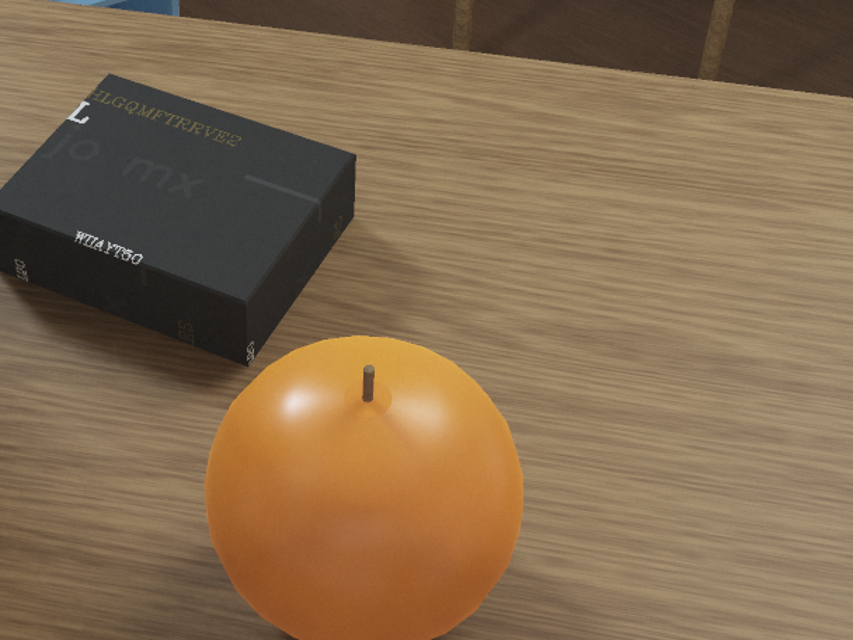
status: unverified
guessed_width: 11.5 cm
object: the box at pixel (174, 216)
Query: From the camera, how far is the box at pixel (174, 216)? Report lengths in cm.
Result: 47.3
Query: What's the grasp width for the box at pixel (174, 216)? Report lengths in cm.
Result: 9.4
